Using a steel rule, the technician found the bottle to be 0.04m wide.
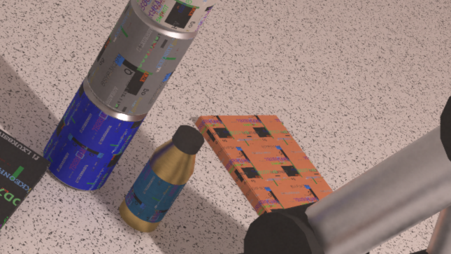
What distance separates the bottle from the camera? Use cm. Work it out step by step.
Real span: about 4.0 cm (your figure)
Edges: (144, 166), (181, 189)
Span in the image = sqrt((181 - 144)^2 + (189 - 166)^2) = 44 px
Focal length: about 1390 px
Depth = focal length * real span / span in the image = 1390 * 4.0 / 44 = 126.4 cm
